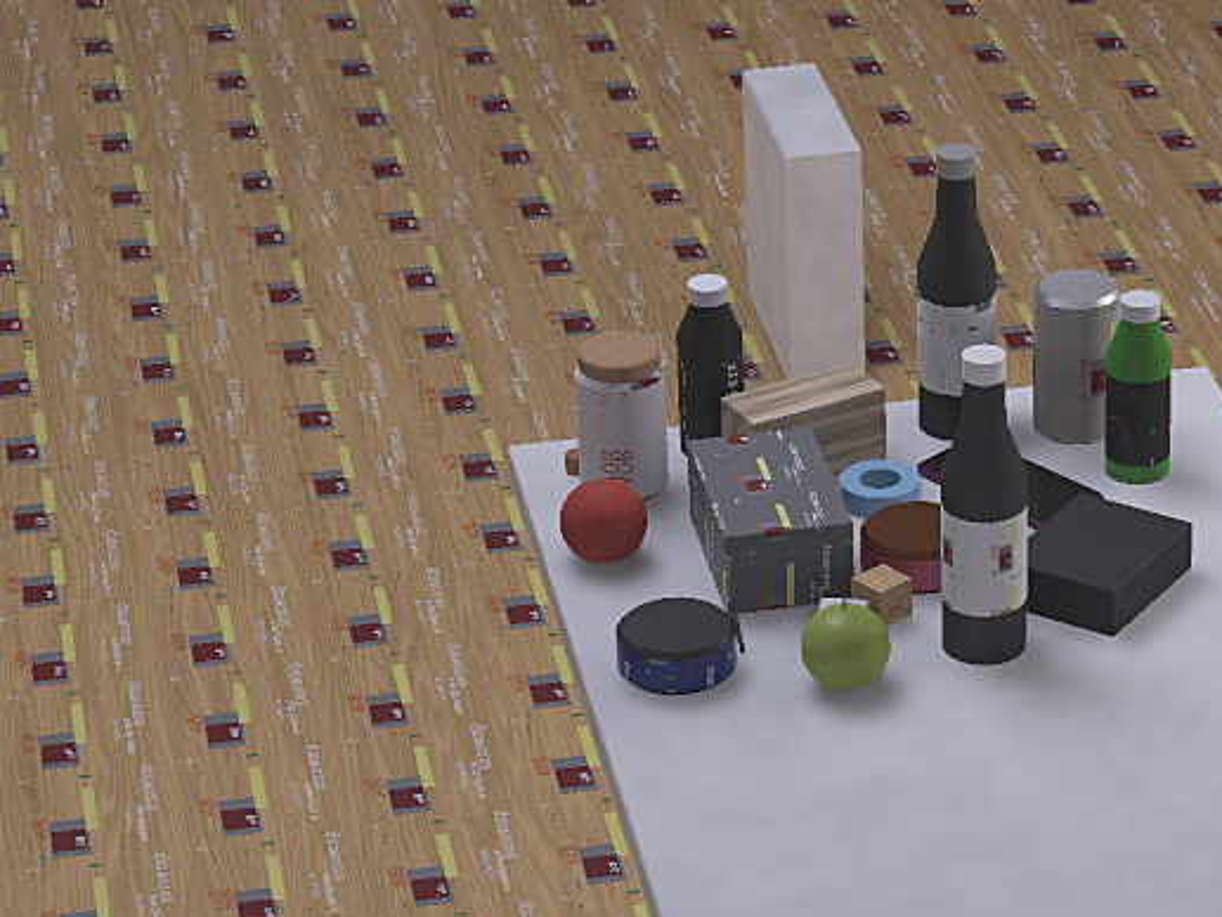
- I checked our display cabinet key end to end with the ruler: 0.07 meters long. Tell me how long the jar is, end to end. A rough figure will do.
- It measures roughly 0.1 meters.
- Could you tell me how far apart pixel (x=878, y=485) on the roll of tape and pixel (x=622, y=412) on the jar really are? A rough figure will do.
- roughly 0.2 meters
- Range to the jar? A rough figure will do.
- It's 3.4 meters away.
